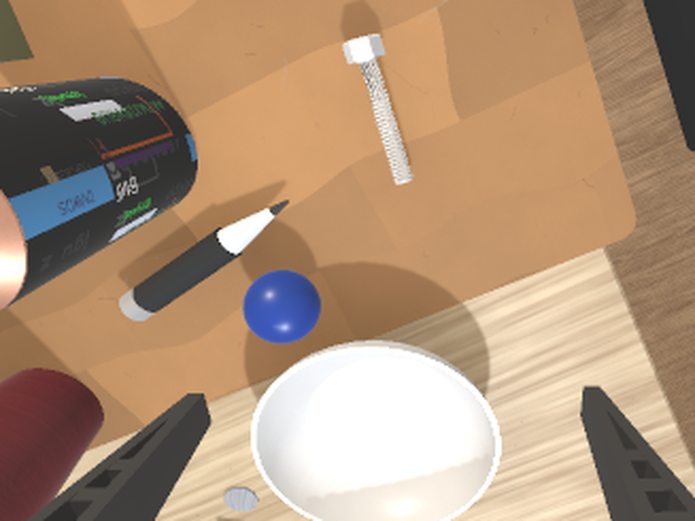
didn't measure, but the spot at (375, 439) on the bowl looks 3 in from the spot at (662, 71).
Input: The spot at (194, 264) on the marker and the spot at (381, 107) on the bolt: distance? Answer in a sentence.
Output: The distance is about 5 in.
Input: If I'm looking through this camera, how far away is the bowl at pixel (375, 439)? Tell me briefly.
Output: 13.1 in or so.
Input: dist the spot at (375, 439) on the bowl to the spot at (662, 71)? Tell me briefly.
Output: roughly 36.4 in
